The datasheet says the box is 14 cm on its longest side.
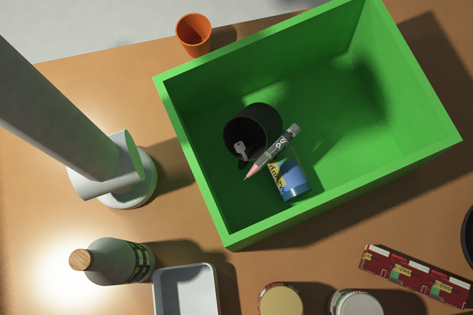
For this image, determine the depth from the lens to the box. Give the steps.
Real size ≈ 14.0 cm, as given
Edges: (362, 255), (467, 298)
Size in pixels = √((467 - 362)² + (298 - 255)²) = 113 px
Focal length ≈ 480 px
Depth = focal length × real size / size in pixels = 480 × 14.0 / 113 = 59.5 cm
